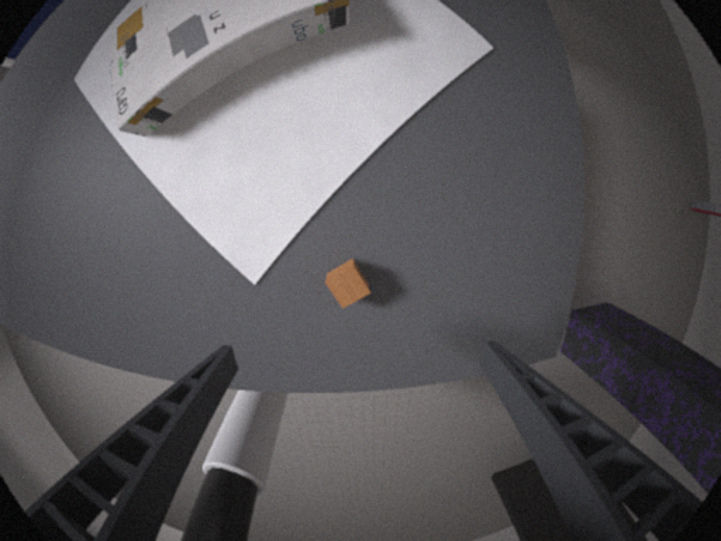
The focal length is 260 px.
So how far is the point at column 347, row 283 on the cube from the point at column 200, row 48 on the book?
0.196 metres
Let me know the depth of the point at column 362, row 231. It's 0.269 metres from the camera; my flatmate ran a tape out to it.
0.269 metres
